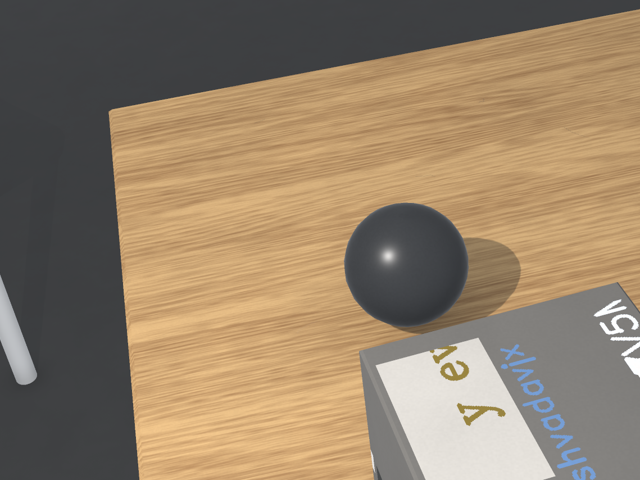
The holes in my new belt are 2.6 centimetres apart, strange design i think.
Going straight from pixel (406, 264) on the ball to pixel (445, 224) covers 2.2 centimetres.
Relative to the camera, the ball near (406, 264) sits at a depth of 36.8 centimetres.
